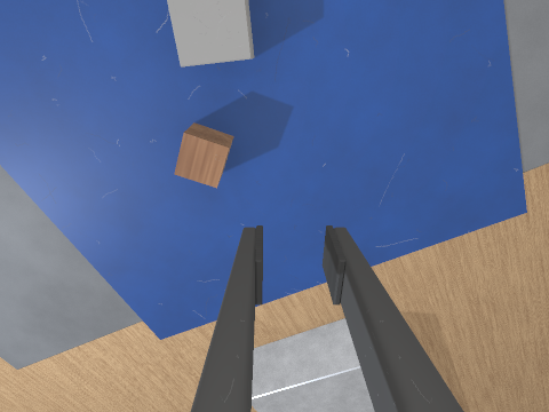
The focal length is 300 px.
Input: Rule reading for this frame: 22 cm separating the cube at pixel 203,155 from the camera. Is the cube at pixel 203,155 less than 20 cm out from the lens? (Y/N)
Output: N
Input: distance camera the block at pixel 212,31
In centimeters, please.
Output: 18 cm from the camera.
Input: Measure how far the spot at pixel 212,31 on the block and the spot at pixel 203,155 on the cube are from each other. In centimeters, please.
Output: 8 cm
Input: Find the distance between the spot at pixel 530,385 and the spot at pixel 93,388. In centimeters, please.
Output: It comes to 251 cm.
